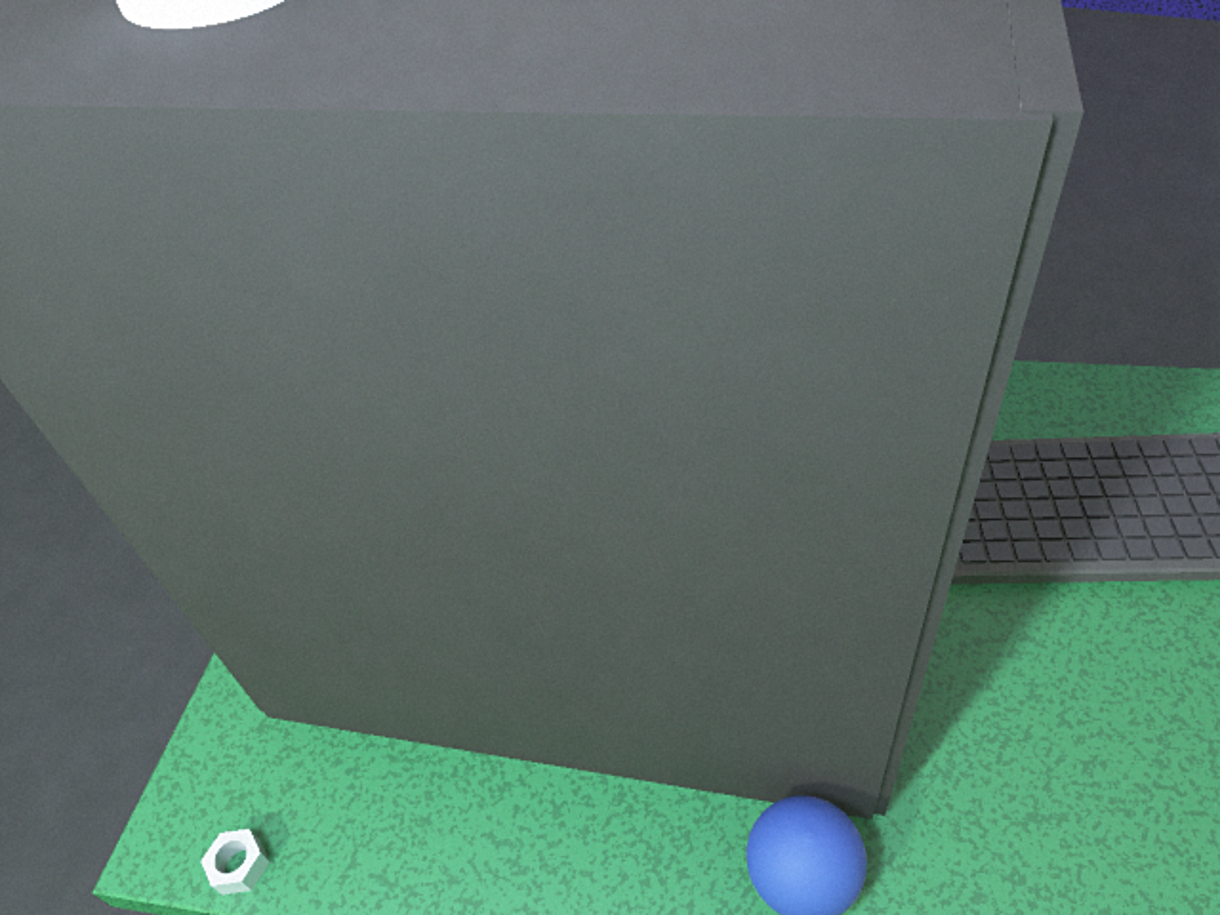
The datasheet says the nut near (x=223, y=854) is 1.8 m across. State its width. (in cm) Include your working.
1.8 m can't be right, so I'll go by the picture.
Distance from the camera ≈ 59.3 cm
Edge pixels: (211, 845), (258, 878)
Size in pixels = √((258 - 211)² + (878 - 845)²) = 57 px
Focal length ≈ 960 px
True size = distance from the camera · size in pixels / focal length = 59.3 · 57 / 960 = 3.5 cm
